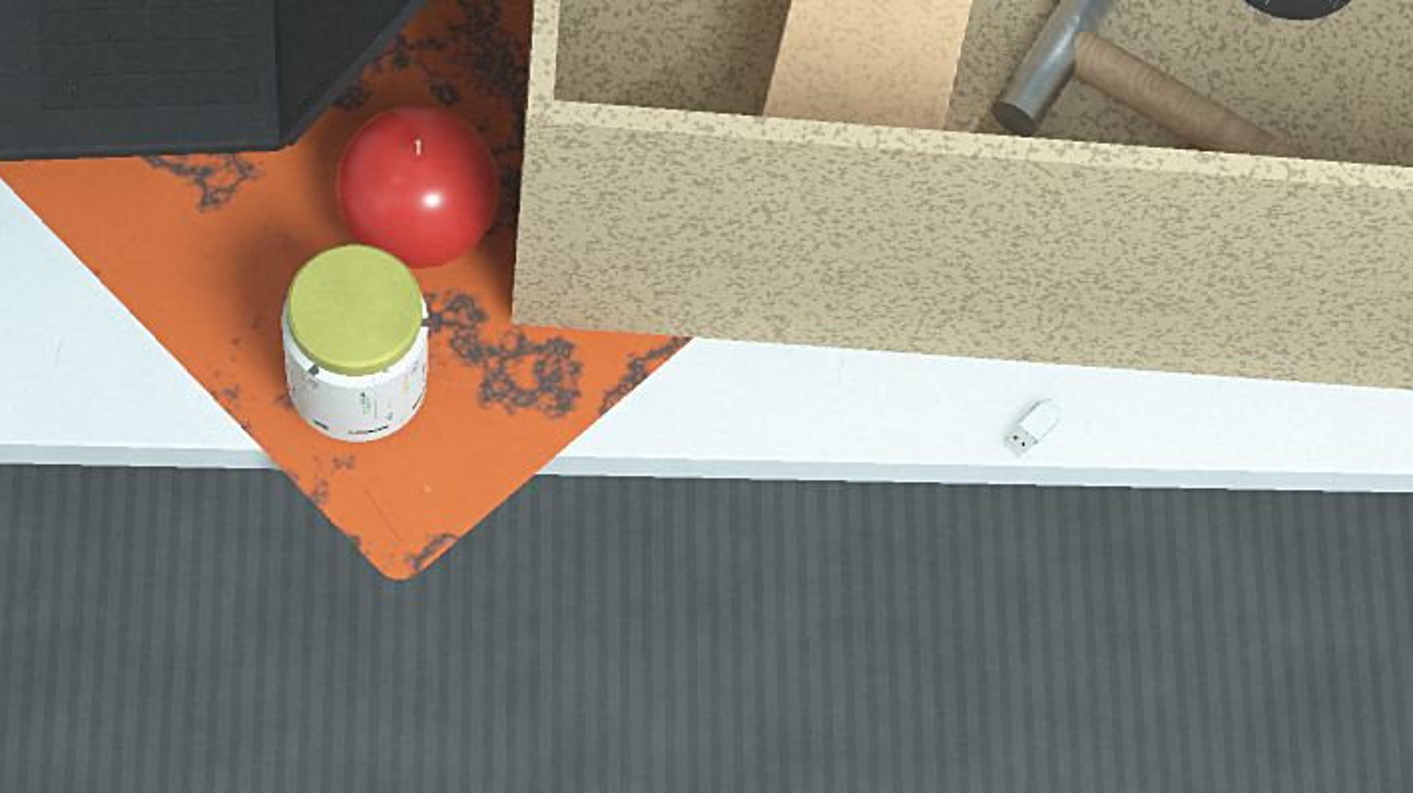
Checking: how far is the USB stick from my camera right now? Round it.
~5 ft
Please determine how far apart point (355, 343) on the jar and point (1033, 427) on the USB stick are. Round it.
~1 ft
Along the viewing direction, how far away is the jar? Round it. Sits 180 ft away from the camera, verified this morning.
Roughly 5 ft. The 180 ft figure must have the wrong number or unit.
